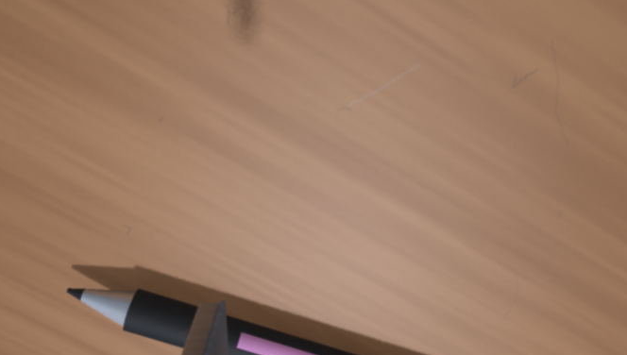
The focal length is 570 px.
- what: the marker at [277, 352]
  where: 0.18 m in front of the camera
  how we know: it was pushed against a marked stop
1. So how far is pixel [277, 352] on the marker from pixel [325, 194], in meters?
roughly 0.054 m
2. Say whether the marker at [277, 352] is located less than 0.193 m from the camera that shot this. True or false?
true
